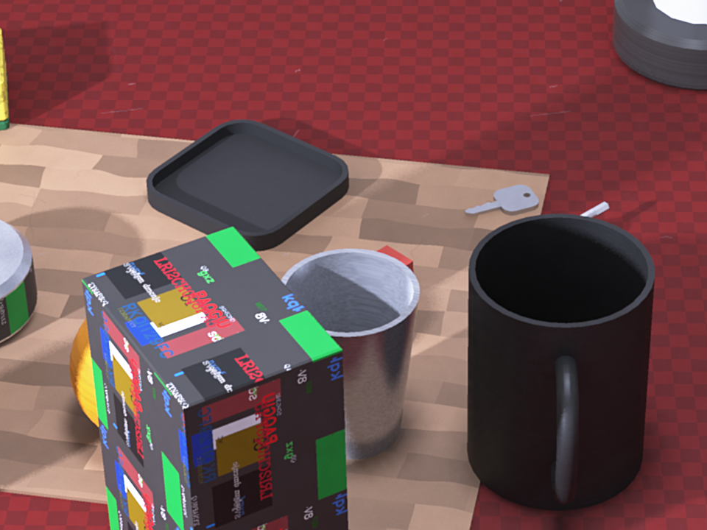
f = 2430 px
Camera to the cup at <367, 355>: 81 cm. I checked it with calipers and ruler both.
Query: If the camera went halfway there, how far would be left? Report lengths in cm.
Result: 40.5 centimetres
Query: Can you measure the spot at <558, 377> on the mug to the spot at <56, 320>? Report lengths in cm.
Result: 22.4 centimetres
